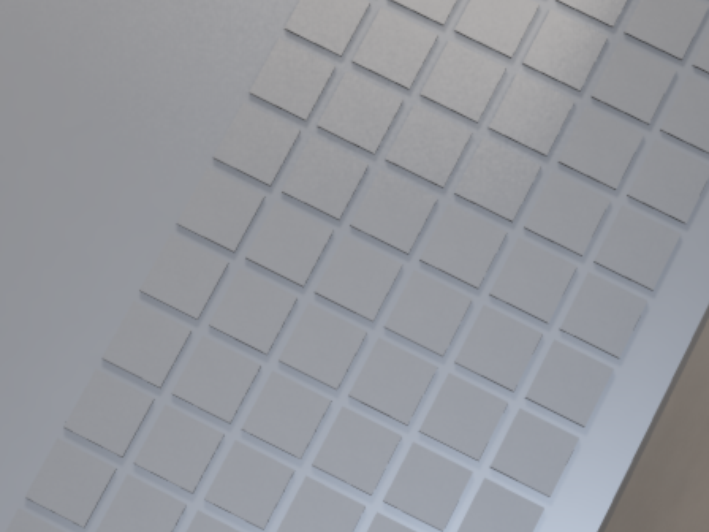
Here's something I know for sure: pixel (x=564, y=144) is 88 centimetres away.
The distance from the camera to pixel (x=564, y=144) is 88 centimetres.
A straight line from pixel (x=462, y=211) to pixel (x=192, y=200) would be 9.1 centimetres long.
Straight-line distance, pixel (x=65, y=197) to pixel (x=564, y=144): 16.9 centimetres.
